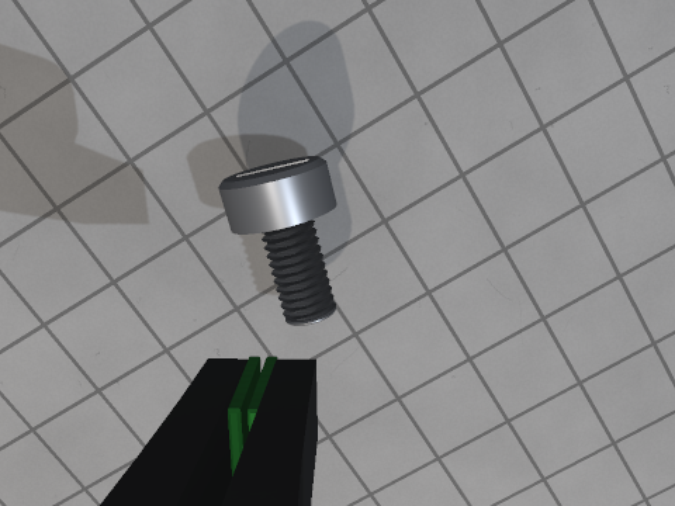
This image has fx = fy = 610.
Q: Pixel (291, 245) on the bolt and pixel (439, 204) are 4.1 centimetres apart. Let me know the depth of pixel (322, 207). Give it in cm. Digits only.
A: 13.6
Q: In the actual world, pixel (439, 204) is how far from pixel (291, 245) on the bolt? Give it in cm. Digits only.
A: 4.1
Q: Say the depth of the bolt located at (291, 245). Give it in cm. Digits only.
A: 14
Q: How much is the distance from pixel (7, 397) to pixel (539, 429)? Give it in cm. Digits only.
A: 14.8
